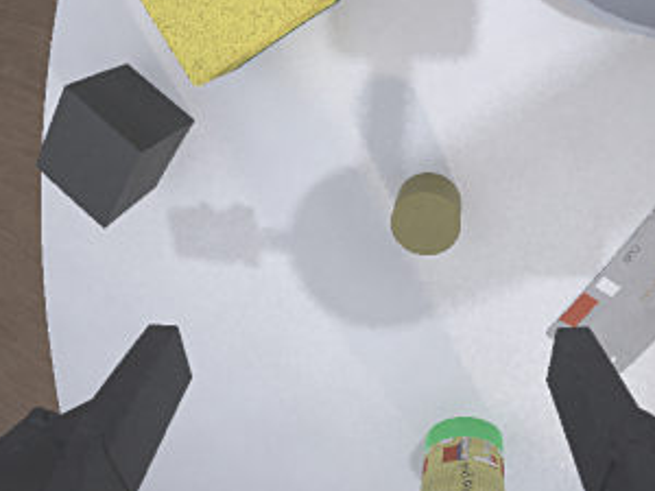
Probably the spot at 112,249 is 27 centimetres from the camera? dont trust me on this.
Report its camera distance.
26.7 centimetres from the camera.

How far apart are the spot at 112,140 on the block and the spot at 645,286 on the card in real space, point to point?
My estimate is 23.8 centimetres.

